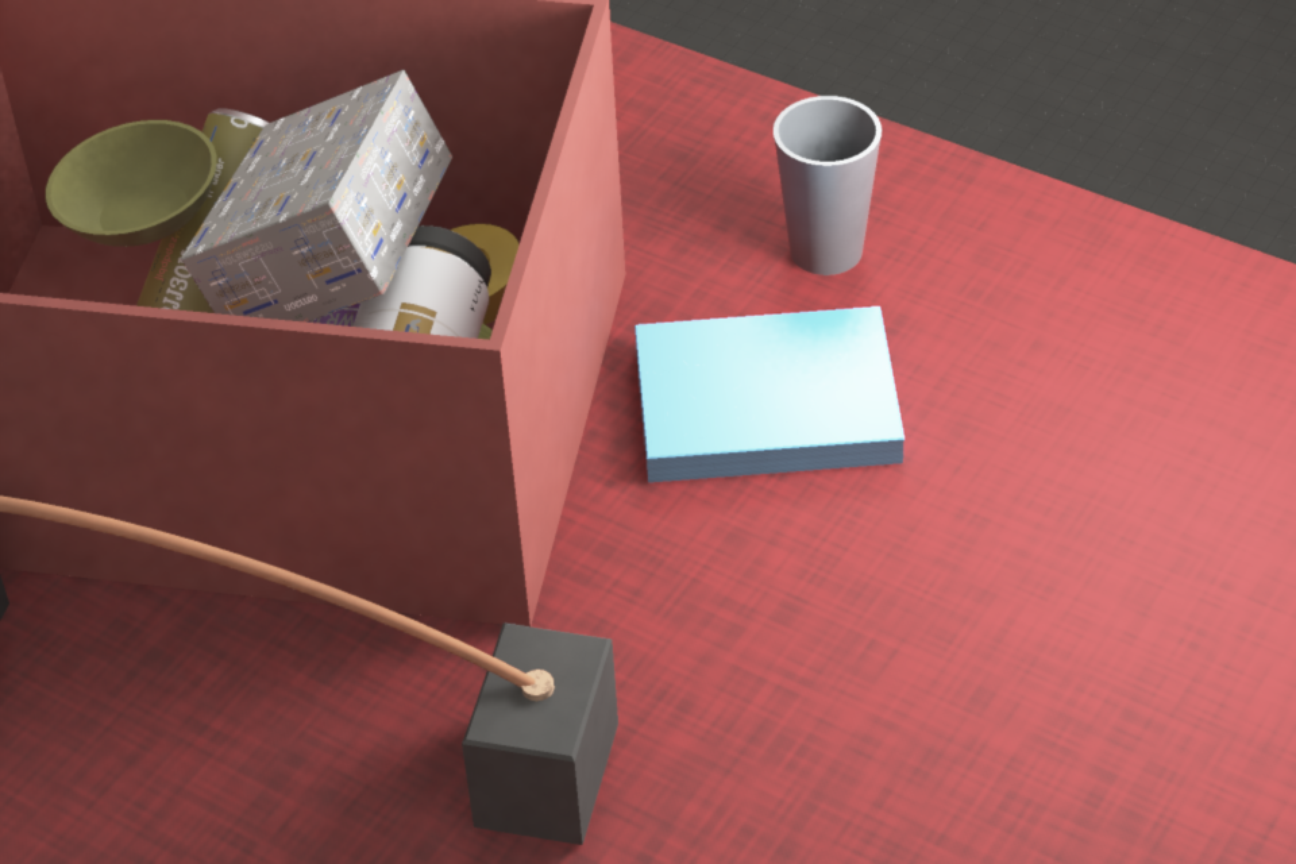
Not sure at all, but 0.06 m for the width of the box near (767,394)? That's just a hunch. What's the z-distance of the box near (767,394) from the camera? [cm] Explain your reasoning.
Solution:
Physical size ≈ 15.3 cm
Edge pixels: (641, 404), (893, 384)
Size in pixels = √((893 - 641)² + (404 - 384)²) = 253 px
Focal length ≈ 2750 px
Depth = focal length × physical size / size in pixels = 2750 × 15.3 / 253 = 166.3 cm
